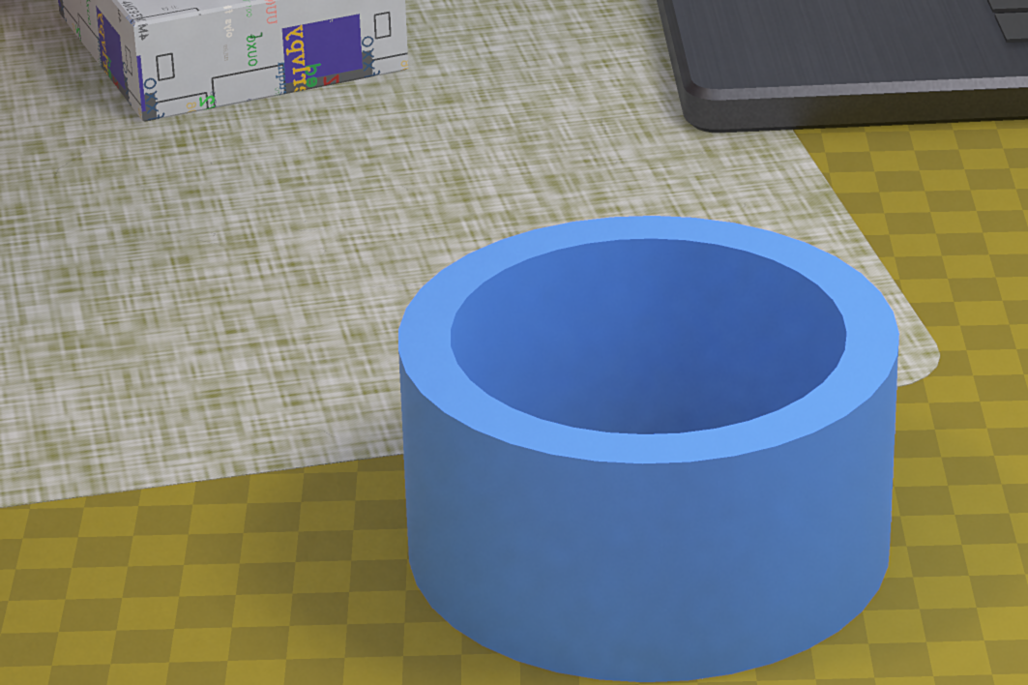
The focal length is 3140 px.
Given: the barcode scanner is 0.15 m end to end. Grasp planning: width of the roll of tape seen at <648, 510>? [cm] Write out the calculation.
Distance from the camera ≈ 59.7 cm
Edges: (403, 448), (894, 448)
Apparent size = 894 - 403 = 491 px
Actual size = distance from the camera × apparent size / focal length = 59.7 × 491 / 3140 = 9.3 cm
